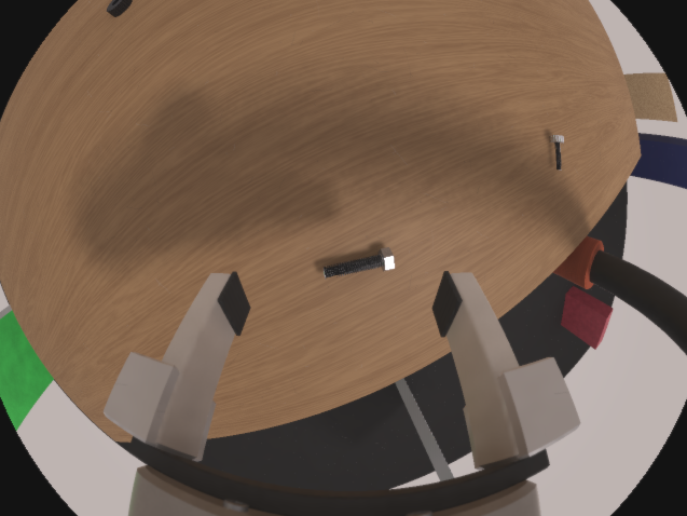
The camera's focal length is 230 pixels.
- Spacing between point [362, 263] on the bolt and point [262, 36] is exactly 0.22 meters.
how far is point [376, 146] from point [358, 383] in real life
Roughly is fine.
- 0.25 meters
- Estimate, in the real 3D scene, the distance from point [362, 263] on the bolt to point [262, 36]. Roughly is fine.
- Straight line: 0.22 meters.
